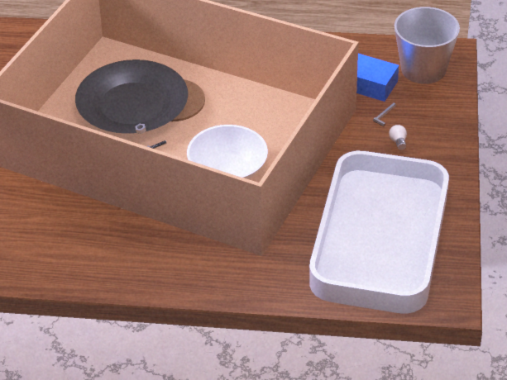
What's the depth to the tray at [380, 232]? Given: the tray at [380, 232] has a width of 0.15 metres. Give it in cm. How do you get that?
Actual size = 15.0 cm, as given
Opposite edges: (322, 220), (437, 242)
Size in the image = √((437 − 322)² + (242 − 220)²) = 117 px
Focal length ≈ 1540 px
Distance from the camera = focal length × actual size / size in the image = 1540 × 15.0 / 117 = 197.4 cm
